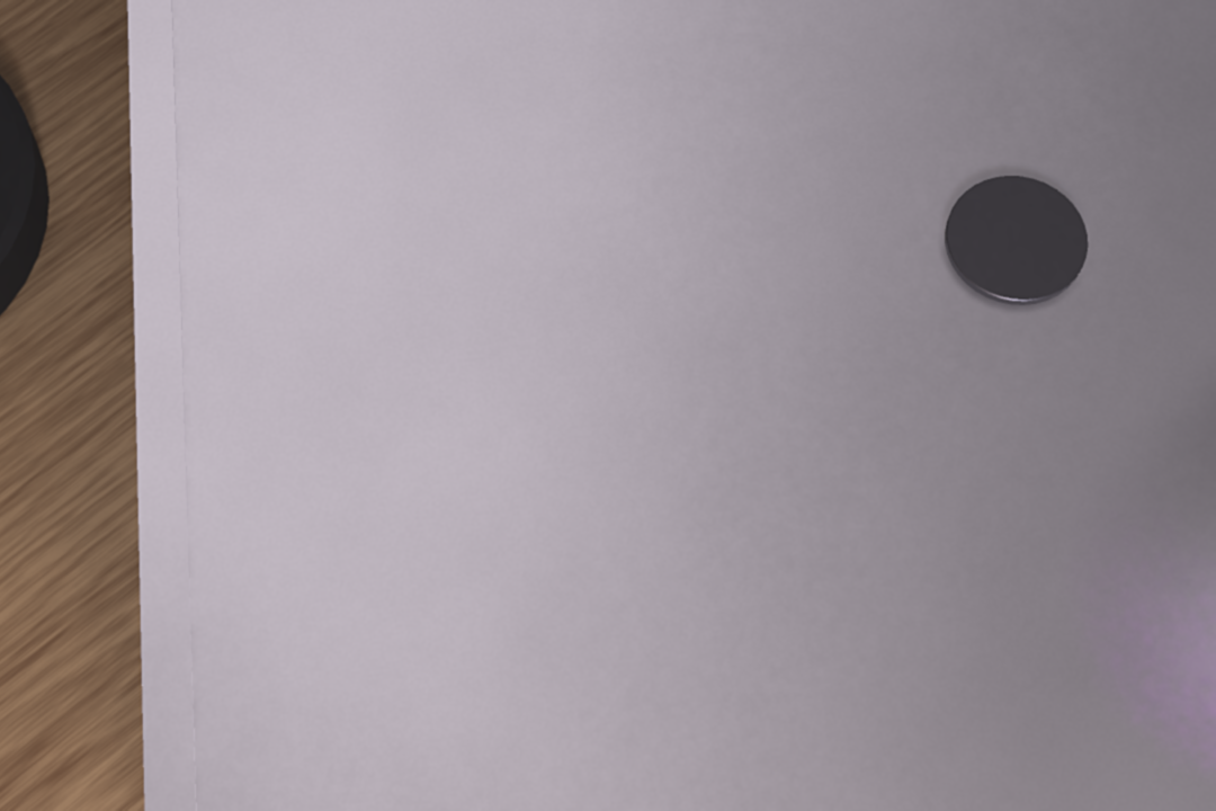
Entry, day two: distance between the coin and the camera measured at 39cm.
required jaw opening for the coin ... 2.5cm
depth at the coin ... 39cm
